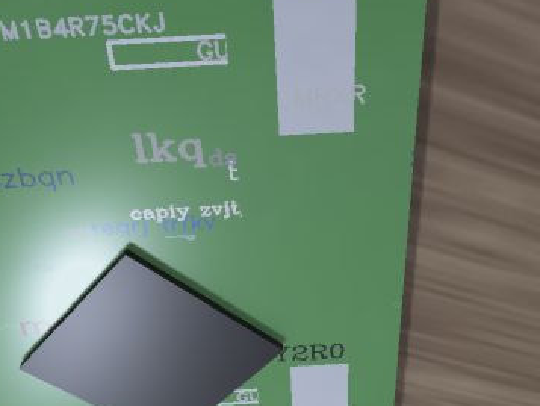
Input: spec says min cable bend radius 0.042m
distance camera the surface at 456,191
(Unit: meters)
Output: 0.191m
